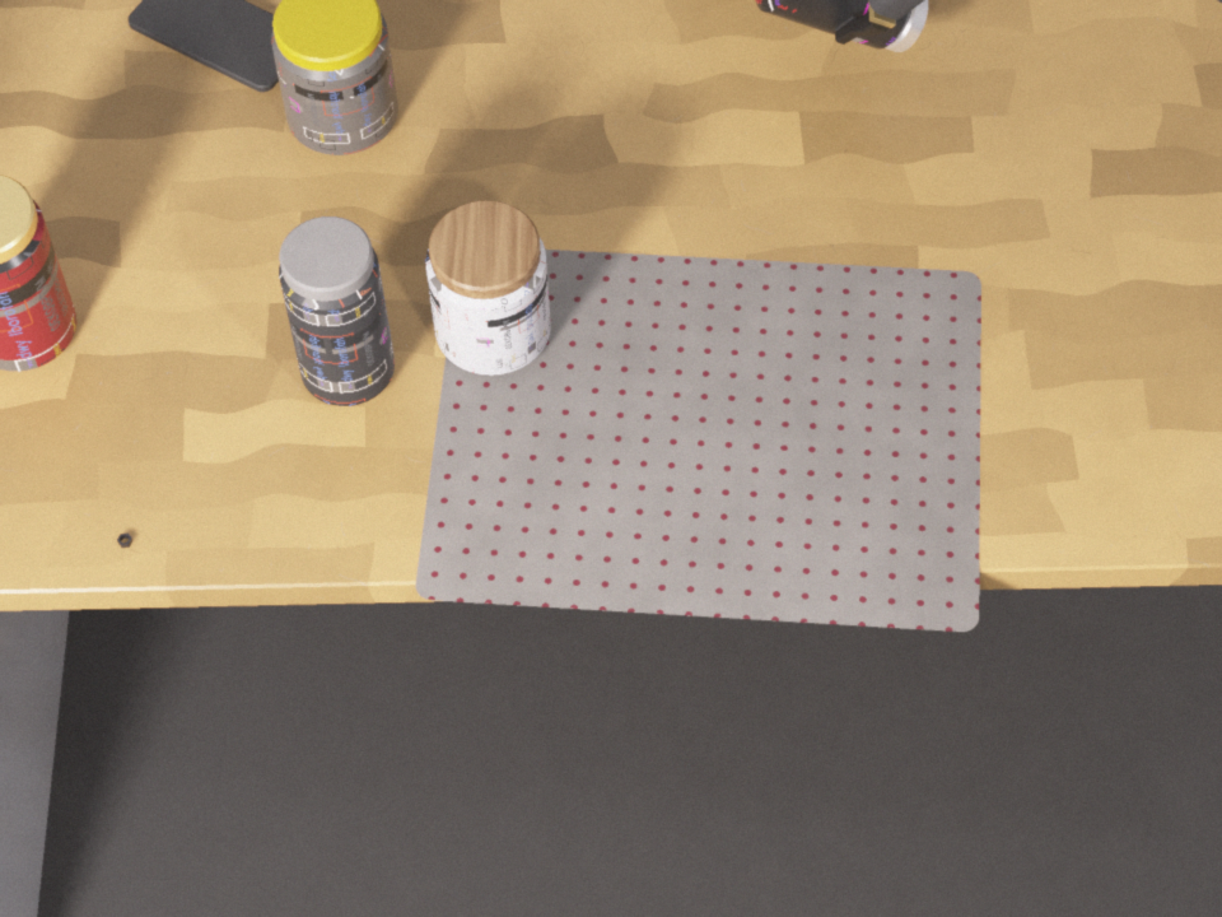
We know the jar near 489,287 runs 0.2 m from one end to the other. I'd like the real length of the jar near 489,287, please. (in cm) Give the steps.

Real span ~ 20.0 cm (as stated)
There's nothing to calculate: the length is 20.0 cm.
